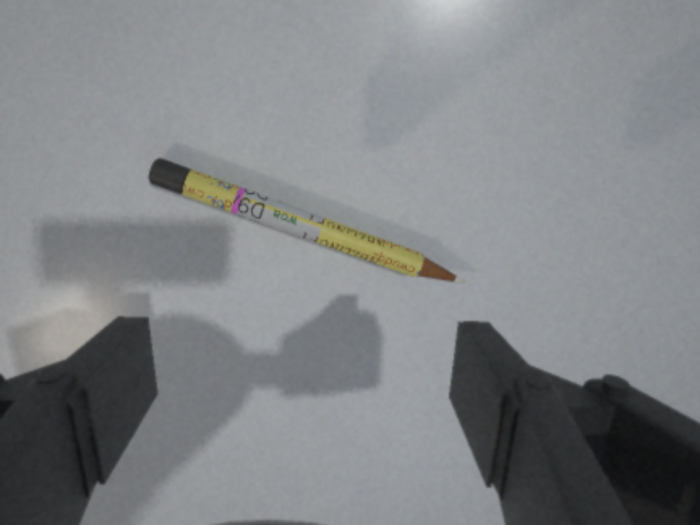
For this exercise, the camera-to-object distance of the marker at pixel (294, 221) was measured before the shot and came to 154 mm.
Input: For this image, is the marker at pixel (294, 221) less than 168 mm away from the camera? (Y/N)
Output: Y
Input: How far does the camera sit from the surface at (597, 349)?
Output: 194 mm
